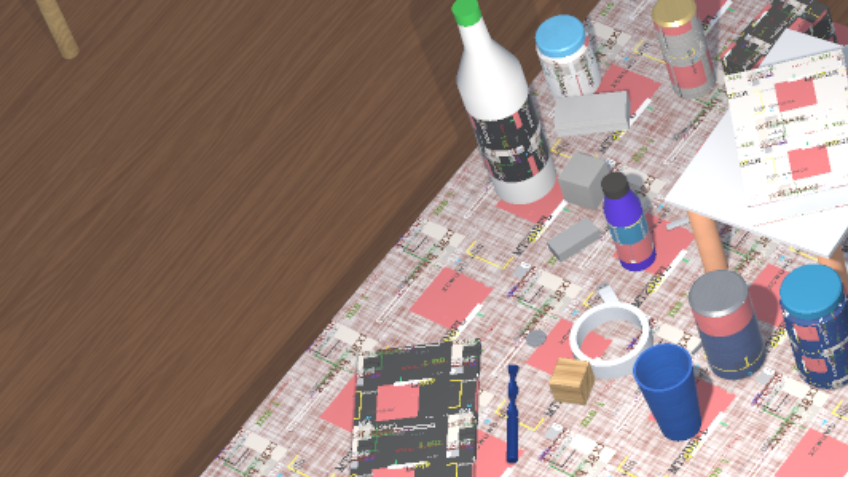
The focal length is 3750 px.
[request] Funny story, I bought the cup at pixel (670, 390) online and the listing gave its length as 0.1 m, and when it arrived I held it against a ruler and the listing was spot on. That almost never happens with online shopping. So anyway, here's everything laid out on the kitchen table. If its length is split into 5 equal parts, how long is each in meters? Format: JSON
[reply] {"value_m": 0.02}
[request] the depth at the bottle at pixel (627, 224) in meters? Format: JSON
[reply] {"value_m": 3.79}
